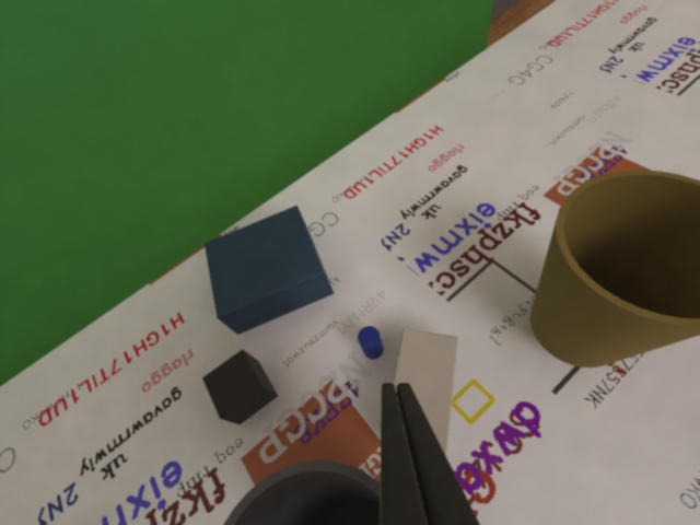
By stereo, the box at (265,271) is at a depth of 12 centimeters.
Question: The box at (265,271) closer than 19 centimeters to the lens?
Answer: Yes

